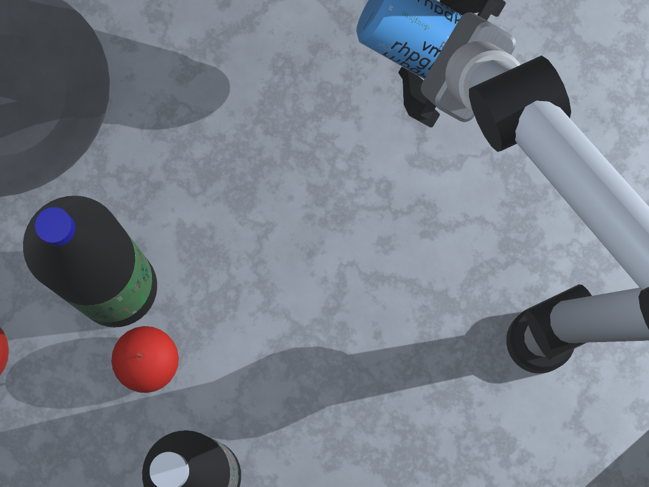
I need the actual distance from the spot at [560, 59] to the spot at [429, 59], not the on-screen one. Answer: 27.3 cm
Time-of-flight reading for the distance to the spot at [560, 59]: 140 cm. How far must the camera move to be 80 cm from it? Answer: 60 cm
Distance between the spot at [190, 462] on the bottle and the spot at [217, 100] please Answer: 48.5 cm
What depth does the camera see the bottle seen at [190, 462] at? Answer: 105.3 cm
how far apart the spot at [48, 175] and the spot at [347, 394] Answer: 40.3 cm
